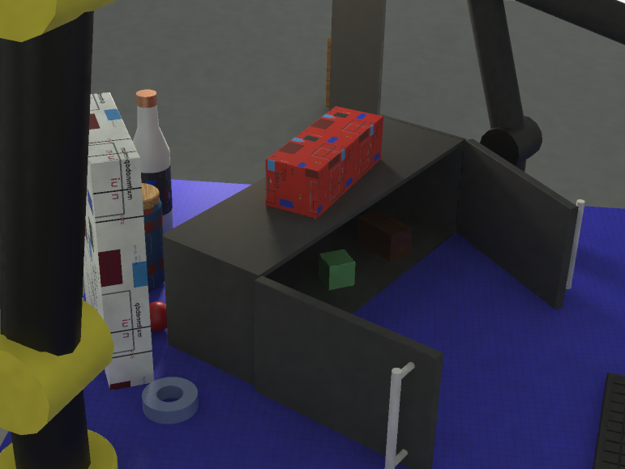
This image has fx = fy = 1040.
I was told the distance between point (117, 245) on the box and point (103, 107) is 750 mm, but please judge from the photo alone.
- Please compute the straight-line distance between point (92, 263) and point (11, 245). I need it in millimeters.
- 333 mm.
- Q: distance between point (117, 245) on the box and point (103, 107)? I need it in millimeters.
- 189 mm.
